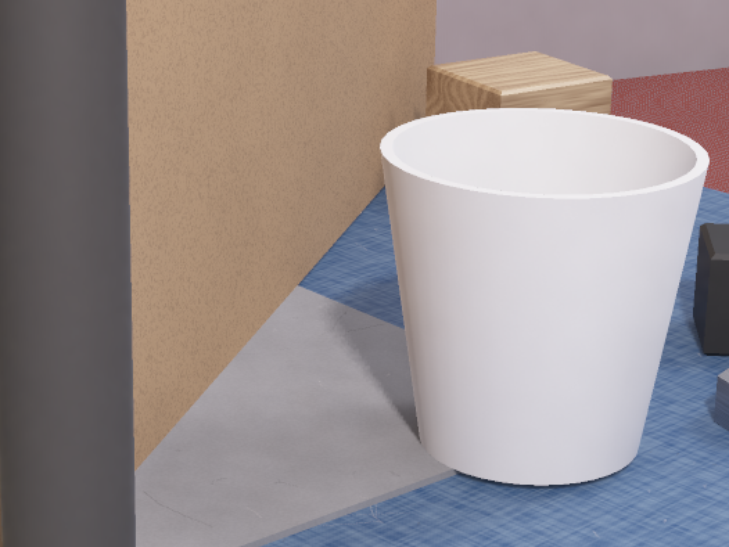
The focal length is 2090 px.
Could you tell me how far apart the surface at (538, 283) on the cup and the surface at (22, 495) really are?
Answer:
194mm
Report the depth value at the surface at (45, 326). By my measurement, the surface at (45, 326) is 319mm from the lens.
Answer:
319mm
